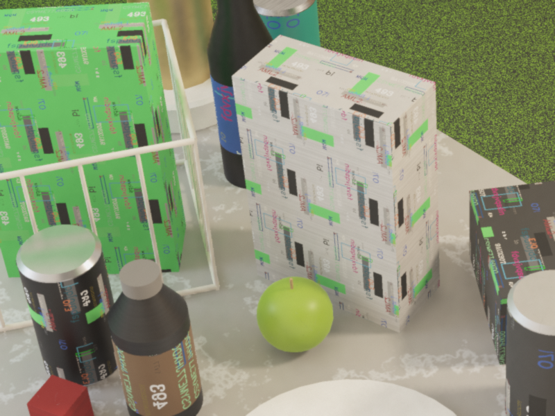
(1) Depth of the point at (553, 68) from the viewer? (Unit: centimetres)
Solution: around 275.8cm
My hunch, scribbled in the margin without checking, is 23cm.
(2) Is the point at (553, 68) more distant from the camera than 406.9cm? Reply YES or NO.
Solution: NO
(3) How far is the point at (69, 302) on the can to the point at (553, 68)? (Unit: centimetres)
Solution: around 182.8cm
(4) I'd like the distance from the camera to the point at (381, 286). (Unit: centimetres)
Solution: around 115.3cm
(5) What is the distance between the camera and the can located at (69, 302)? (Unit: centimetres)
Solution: around 109.8cm
